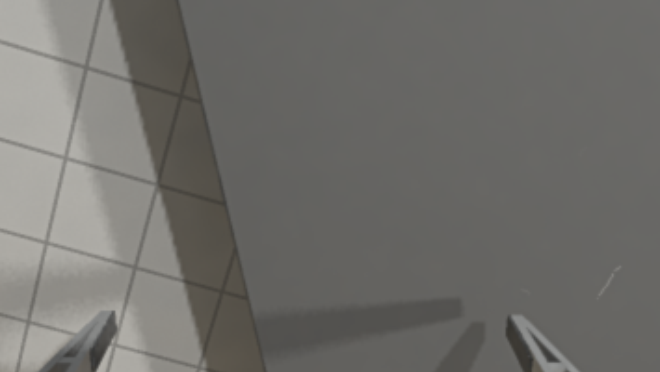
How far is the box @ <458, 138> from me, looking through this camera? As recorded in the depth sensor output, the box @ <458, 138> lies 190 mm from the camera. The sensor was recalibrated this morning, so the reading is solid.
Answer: 190 mm
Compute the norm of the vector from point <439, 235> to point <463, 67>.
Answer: 50 mm
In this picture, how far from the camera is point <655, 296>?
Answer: 208 mm
